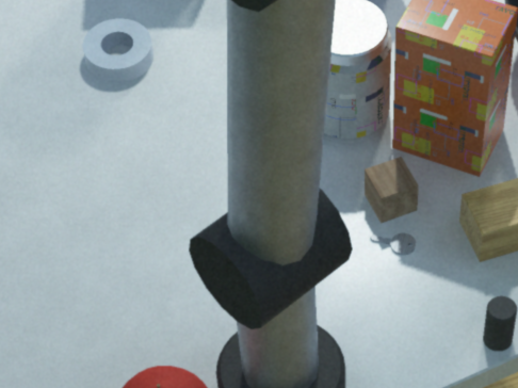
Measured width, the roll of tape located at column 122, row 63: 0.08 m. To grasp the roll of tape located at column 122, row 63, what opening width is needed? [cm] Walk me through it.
Real size = 8.0 cm (as stated)
There's nothing to calculate: the width is 8.0 cm.
